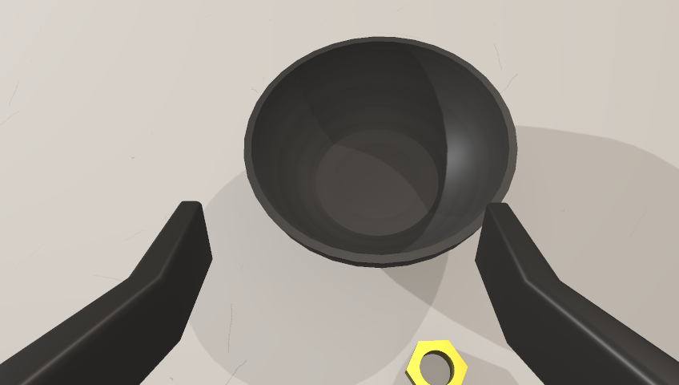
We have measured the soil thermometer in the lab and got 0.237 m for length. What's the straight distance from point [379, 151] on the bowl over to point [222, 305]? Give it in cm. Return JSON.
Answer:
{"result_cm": 10}
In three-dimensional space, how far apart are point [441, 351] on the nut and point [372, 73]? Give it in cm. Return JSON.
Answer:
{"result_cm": 12.6}
